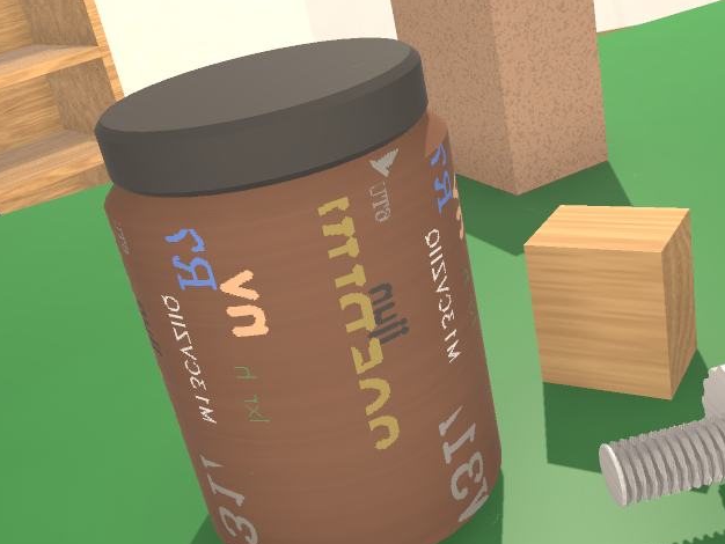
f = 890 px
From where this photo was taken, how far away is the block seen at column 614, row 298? The distance between the lens and the block seen at column 614, row 298 is 264 mm.
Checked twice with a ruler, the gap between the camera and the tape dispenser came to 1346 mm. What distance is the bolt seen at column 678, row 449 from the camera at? The depth of the bolt seen at column 678, row 449 is 211 mm.
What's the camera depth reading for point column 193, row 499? Point column 193, row 499 sits 273 mm from the camera.
